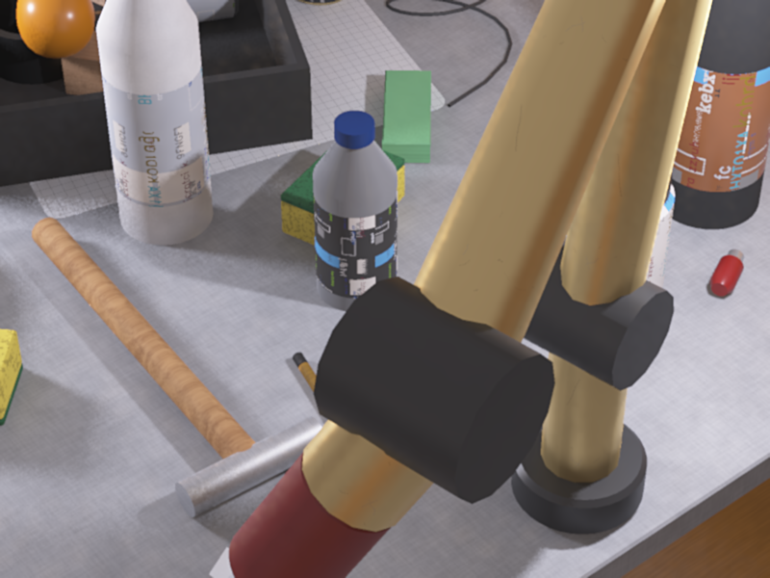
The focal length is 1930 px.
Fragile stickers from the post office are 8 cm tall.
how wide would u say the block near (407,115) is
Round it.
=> 4 cm
